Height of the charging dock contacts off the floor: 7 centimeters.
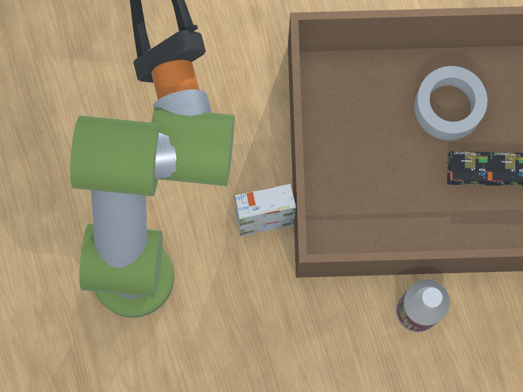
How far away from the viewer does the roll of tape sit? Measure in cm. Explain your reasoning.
True size ≈ 11.3 cm
Opposite edges: (419, 87), (481, 118)
Size in the image = √((481 - 419)² + (118 - 87)²) = 69 px
Focal length ≈ 1310 px
Distance = focal length · true size / size in the image = 1310 · 11.3 / 69 = 214.5 cm
